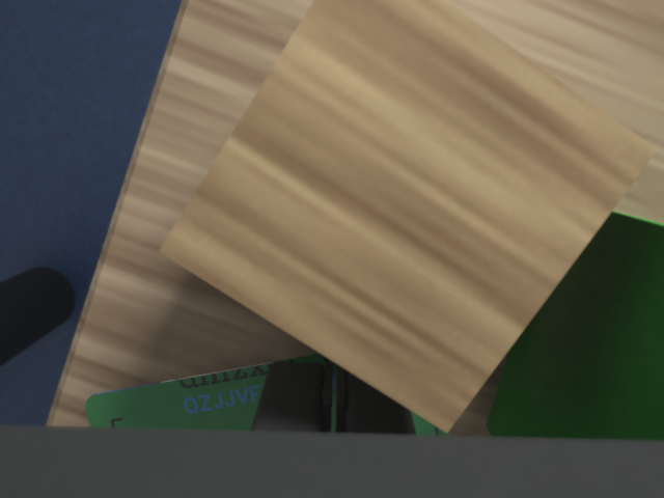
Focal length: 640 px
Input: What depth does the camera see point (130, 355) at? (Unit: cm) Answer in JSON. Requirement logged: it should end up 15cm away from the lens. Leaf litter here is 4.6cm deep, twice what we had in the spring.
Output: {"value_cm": 15.4}
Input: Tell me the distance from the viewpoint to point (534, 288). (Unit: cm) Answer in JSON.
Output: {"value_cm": 9.6}
